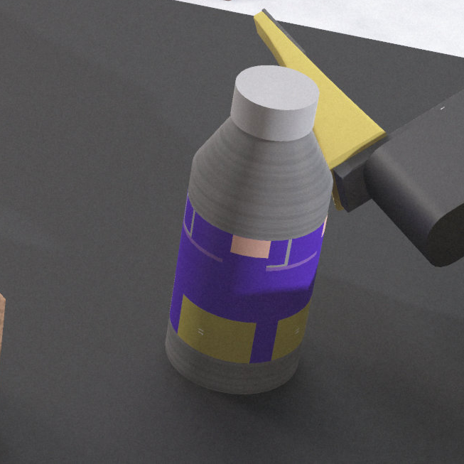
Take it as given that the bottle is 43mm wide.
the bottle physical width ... 43mm
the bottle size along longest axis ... 106mm
